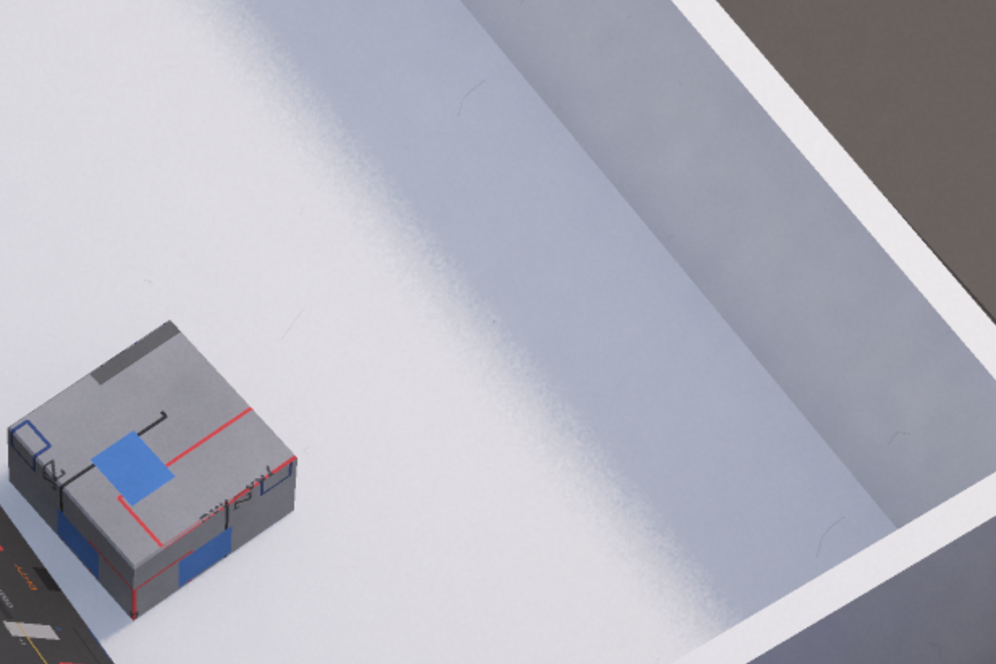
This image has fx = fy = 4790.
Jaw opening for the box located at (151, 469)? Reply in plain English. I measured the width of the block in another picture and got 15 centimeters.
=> Just about 7 centimeters.
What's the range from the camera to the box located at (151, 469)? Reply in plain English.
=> I'd say 146 centimeters.
